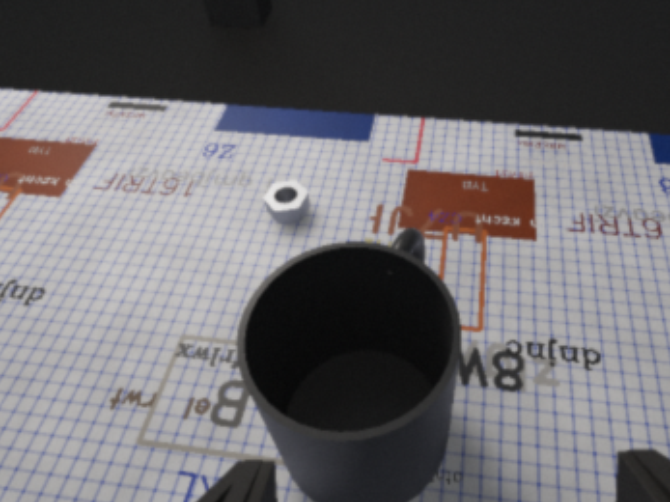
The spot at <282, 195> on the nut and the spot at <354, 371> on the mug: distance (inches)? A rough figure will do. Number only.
6

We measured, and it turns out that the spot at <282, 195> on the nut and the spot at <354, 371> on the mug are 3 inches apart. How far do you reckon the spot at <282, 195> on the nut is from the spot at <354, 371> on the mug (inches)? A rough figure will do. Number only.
3

